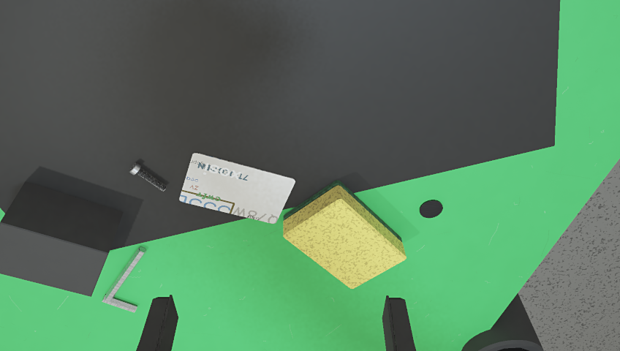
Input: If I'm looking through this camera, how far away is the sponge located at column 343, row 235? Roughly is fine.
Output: 43 centimeters
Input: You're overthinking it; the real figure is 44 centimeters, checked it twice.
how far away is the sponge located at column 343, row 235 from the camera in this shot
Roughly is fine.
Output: 44 centimeters
